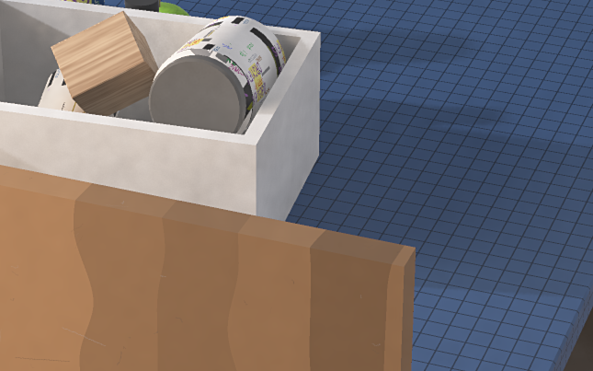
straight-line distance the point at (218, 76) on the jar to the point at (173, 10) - 1 ft
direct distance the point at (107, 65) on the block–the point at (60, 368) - 2 ft
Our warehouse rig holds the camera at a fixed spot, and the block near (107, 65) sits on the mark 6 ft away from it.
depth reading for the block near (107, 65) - 6 ft
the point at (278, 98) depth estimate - 6 ft
